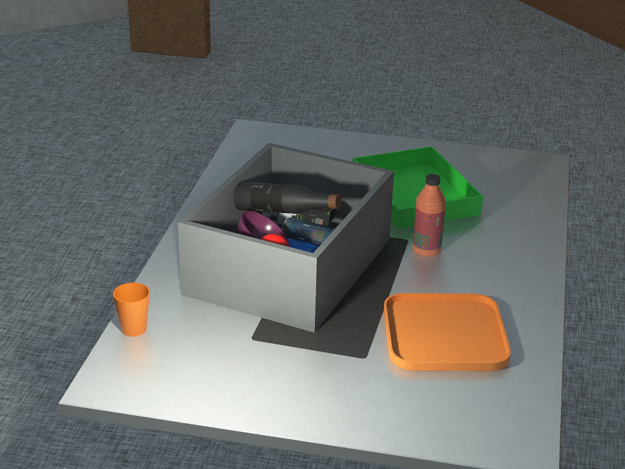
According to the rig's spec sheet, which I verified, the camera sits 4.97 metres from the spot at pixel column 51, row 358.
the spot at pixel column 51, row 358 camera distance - 4.97 metres
